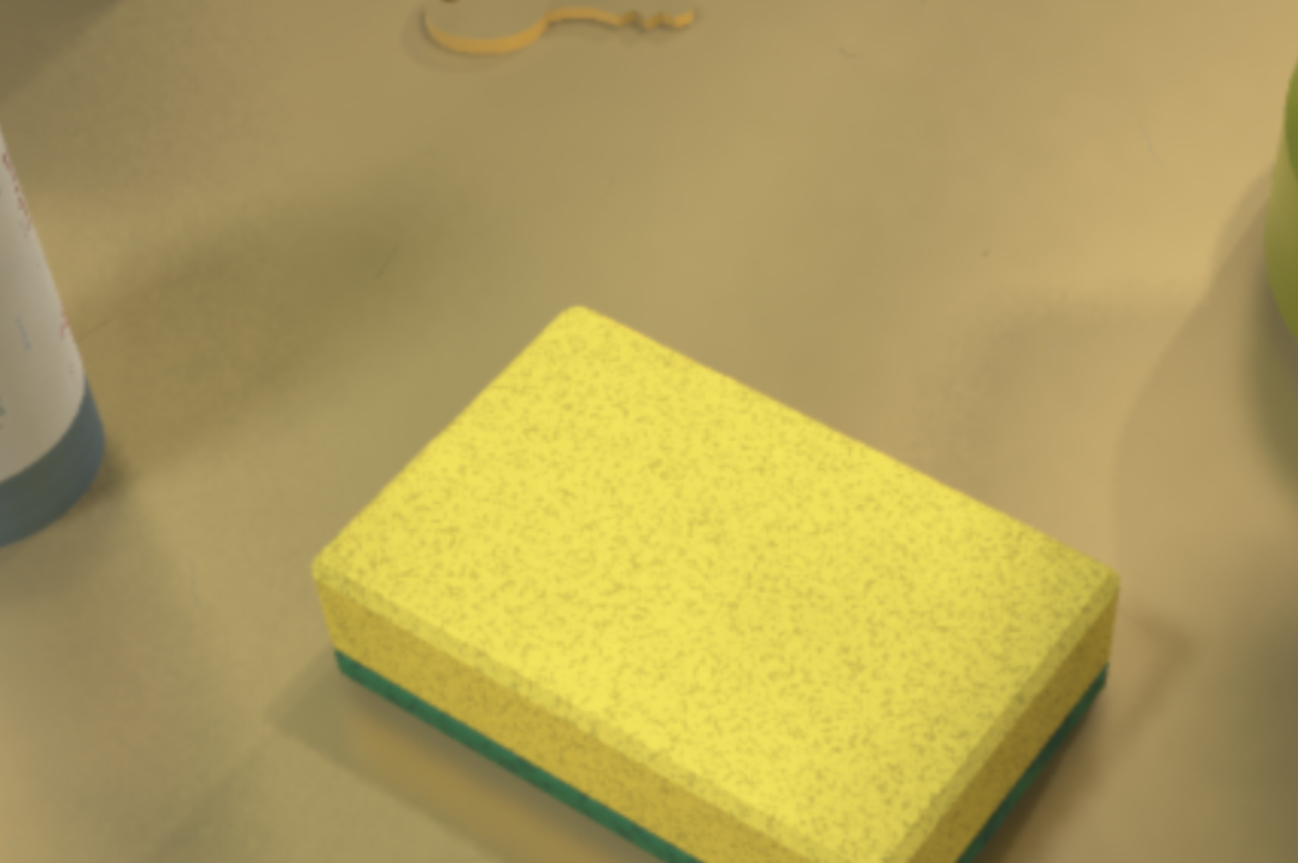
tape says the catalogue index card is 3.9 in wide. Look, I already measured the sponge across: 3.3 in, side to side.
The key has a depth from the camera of 23 in.
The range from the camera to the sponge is 17.4 in.
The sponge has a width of 3.3 in.
